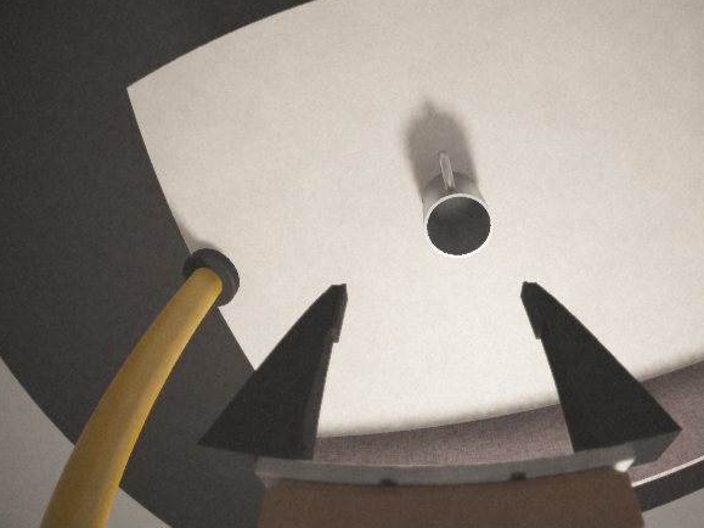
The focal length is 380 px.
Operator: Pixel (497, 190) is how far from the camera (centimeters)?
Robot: 42.1 cm
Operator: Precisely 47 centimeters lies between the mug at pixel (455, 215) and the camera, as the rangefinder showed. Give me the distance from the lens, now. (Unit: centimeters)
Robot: 47 cm
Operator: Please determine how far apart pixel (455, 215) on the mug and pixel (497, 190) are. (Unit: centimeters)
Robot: 6.5 cm
